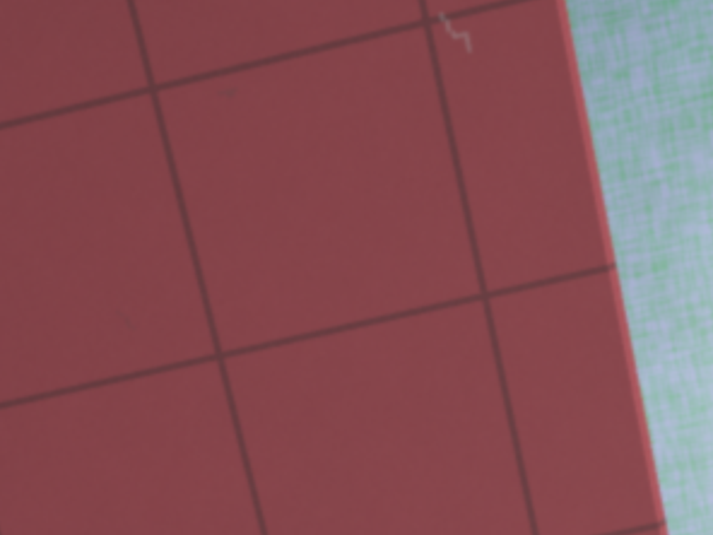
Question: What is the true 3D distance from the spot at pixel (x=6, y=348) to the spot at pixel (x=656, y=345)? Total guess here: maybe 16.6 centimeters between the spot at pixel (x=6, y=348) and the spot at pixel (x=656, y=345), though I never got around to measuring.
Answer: It's about 80.7 centimeters.

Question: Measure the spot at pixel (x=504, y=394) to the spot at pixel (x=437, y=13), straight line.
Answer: I get 7 centimeters.

